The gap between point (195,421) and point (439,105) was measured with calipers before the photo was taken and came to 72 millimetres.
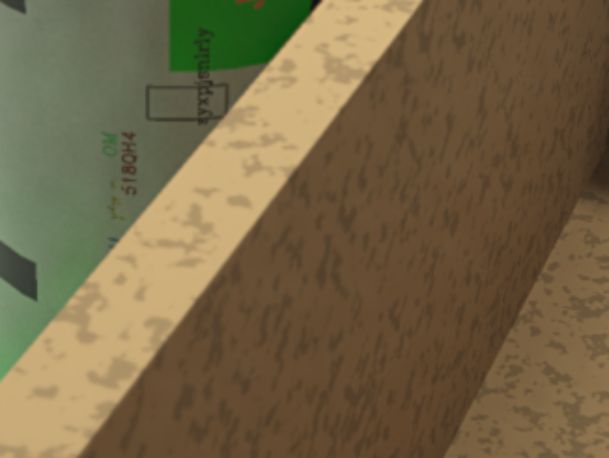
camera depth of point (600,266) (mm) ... 342
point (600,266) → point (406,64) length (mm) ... 128
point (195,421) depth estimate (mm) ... 184
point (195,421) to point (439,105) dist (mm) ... 72
